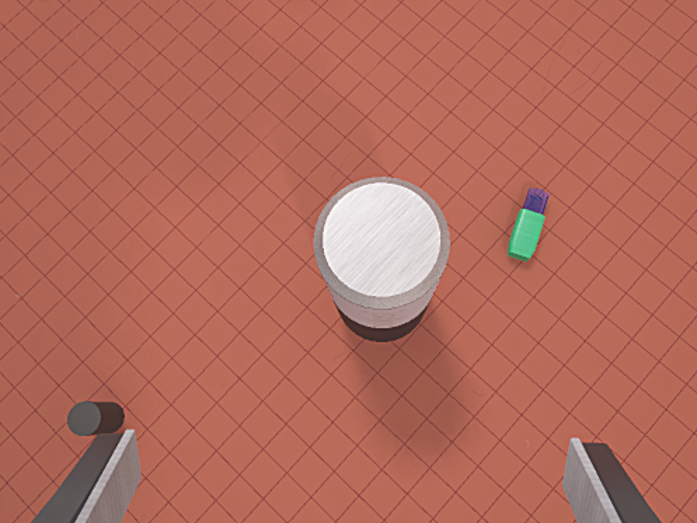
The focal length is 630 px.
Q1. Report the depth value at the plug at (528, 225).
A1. 36.3 centimetres from the camera.

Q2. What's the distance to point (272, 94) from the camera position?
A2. That's 40.4 centimetres.

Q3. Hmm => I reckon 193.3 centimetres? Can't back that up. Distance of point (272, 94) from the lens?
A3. 40.4 centimetres, roughly.

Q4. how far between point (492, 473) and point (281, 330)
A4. That's roughly 14.4 centimetres.

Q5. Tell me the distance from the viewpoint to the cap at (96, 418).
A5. It's roughly 33.2 centimetres from the lens.

